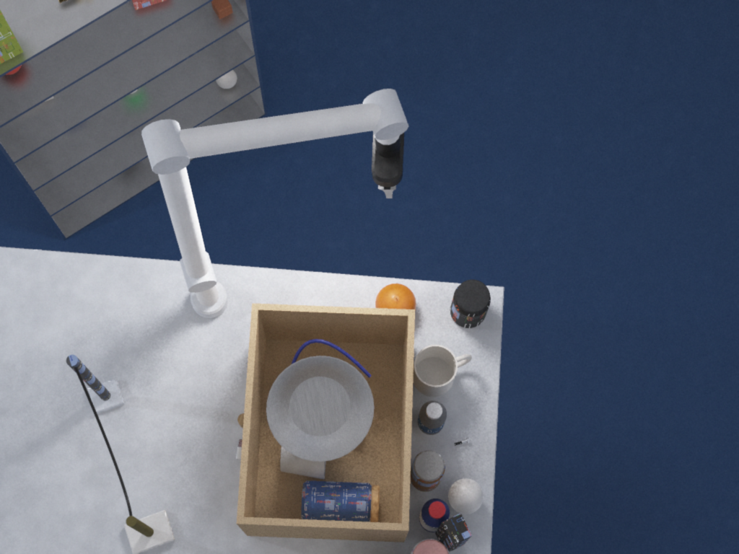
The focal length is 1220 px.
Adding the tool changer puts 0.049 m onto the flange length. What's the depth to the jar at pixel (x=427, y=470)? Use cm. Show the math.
Physical size ≈ 5.9 cm
Opposite edges: (411, 466), (442, 475)
Apparent size = √((442 − 411)² + (475 − 466)²) = 32 px
Depth = focal length × physical size ÷ apparent size = 1220 × 5.9 ÷ 32 = 224.9 cm
